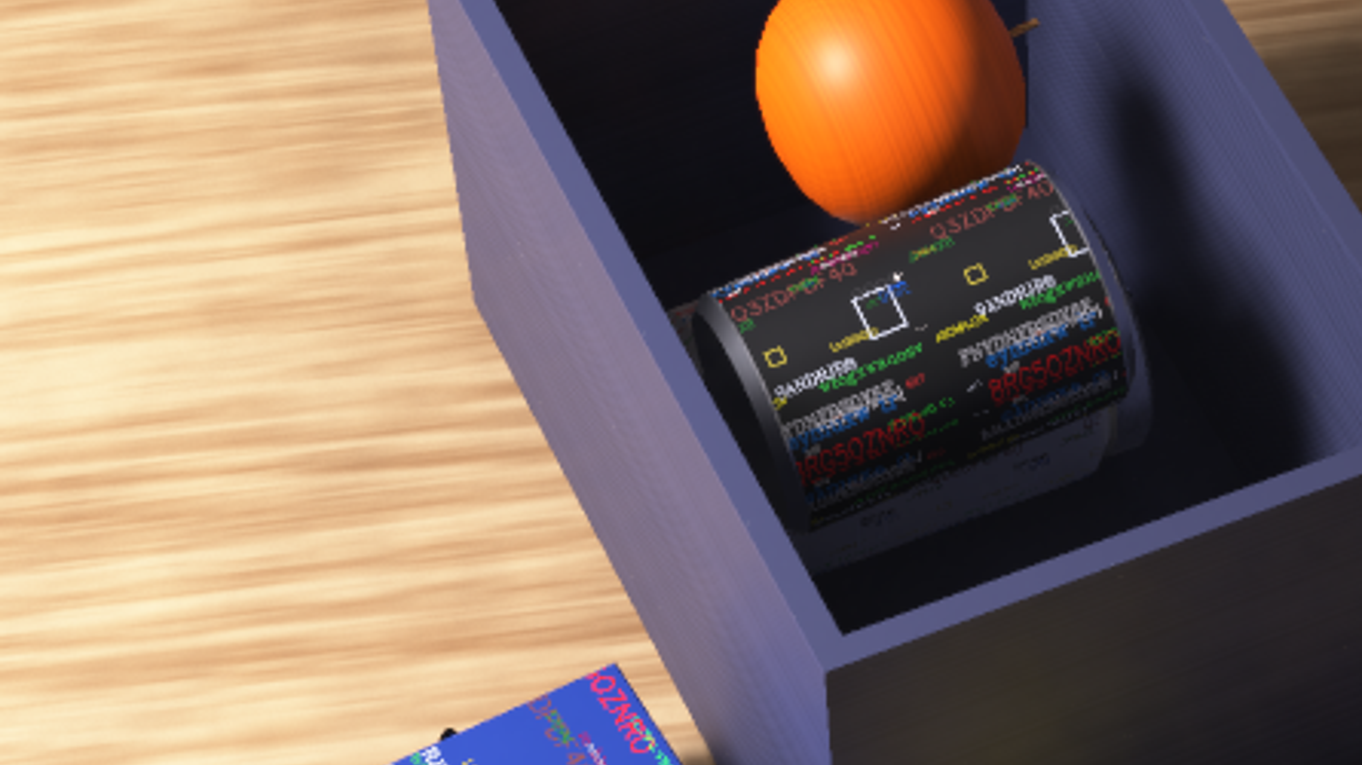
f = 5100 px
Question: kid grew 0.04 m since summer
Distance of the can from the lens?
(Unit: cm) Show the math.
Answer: Physical size ≈ 7.2 cm
Opposite edges: (867, 228), (966, 465)
Size in the image = sqrt((966 - 867)^2 + (465 - 228)^2) = 257 px
Depth = focal length * physical size / size in the image = 5100 * 7.2 / 257 = 142.9 cm
